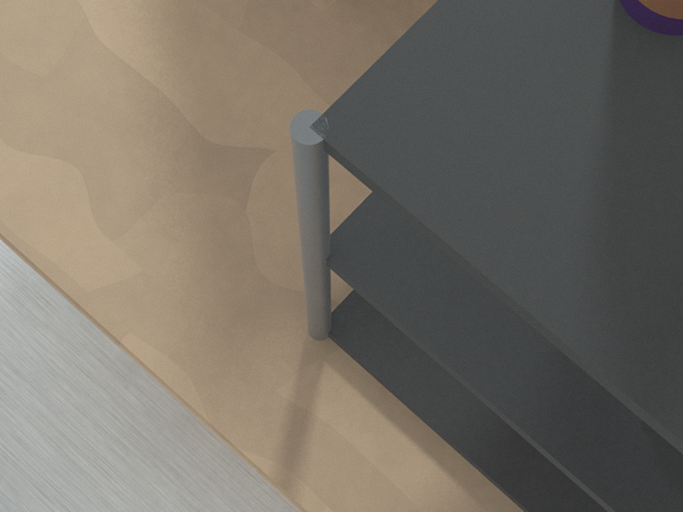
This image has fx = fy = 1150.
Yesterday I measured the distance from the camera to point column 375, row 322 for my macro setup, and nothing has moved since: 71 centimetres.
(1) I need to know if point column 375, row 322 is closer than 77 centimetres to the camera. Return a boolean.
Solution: true
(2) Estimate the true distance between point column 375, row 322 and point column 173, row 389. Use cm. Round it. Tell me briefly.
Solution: I get 13 centimetres.
